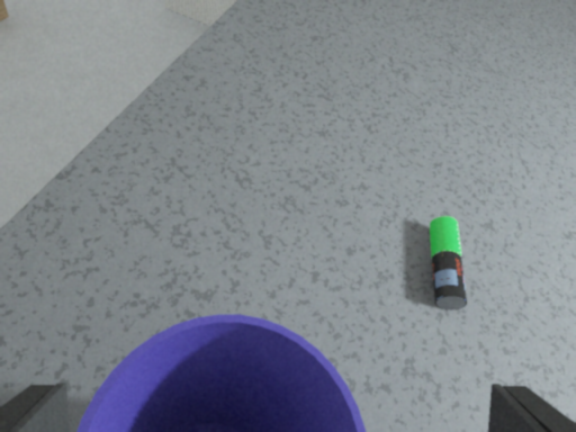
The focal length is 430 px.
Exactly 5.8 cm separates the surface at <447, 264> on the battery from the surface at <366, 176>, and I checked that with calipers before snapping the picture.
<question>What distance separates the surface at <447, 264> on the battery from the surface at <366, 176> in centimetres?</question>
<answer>5.8 cm.</answer>
